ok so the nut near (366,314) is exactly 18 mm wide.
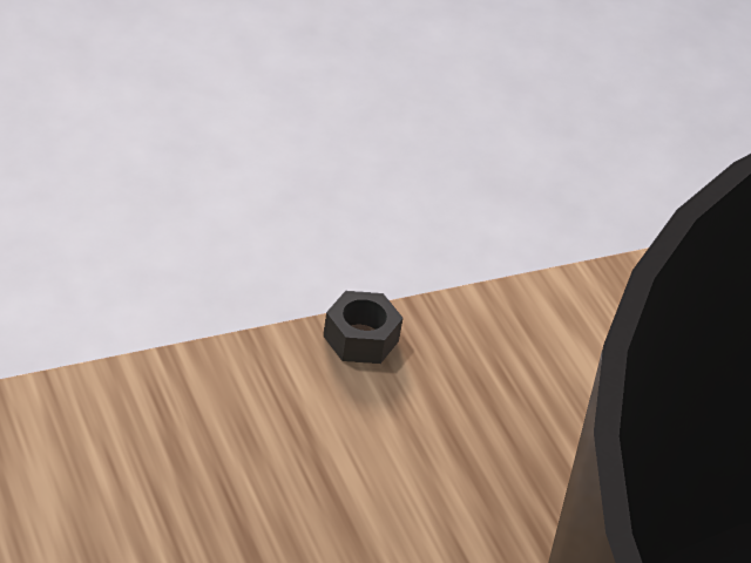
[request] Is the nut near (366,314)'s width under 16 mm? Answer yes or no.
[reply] no
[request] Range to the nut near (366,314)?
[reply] 445 mm
